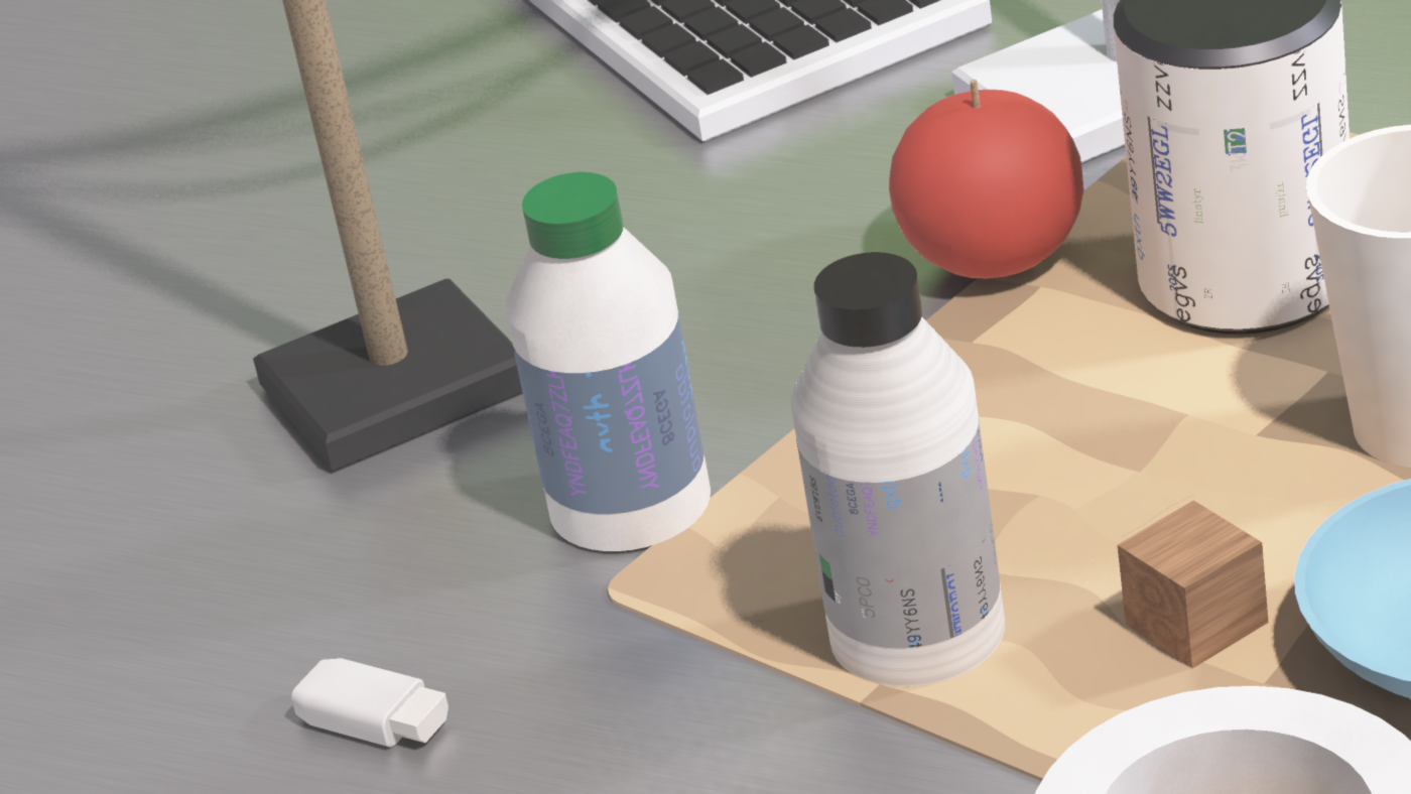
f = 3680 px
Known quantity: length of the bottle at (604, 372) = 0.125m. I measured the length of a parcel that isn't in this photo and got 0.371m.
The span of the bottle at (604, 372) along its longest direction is 0.125m.
